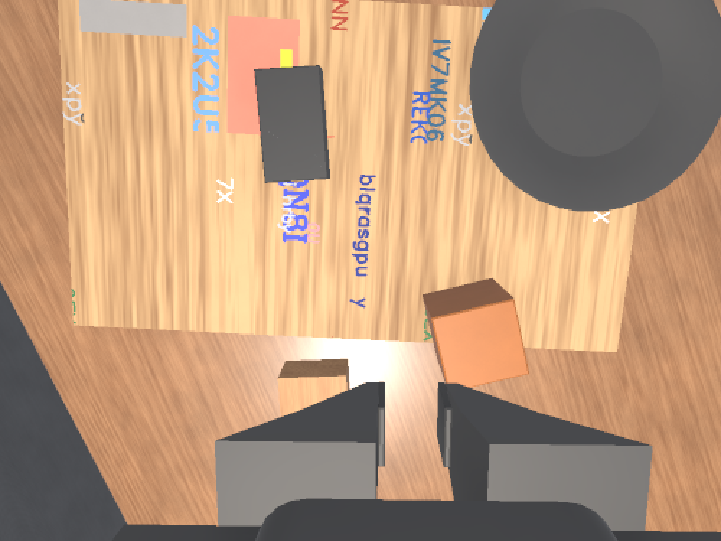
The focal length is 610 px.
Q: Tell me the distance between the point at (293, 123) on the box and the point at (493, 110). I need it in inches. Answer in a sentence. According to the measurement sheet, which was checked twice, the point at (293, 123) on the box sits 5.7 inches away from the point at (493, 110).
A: As the crow flies, the point at (293, 123) on the box to the point at (493, 110) is 5.7 inches.
